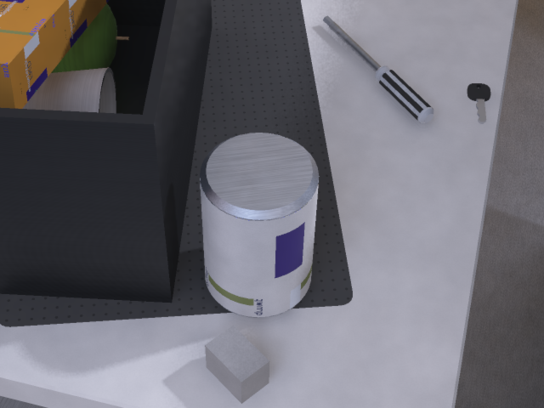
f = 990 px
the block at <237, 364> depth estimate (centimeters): 61.8
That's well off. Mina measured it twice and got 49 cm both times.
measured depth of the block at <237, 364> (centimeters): 49
